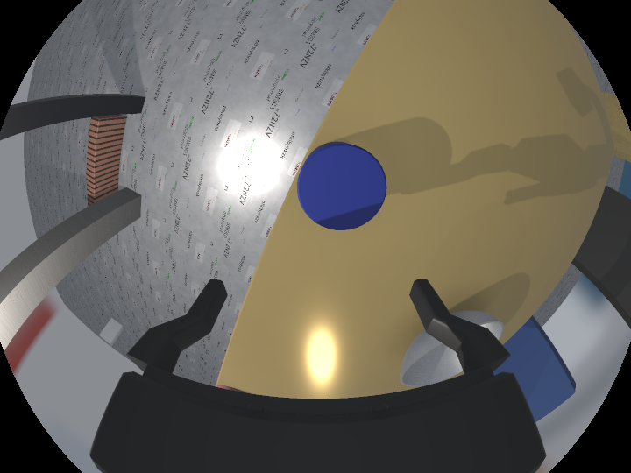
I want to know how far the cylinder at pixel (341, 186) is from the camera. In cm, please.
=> 10.9 cm
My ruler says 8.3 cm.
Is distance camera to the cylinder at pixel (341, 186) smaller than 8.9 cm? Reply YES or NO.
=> YES
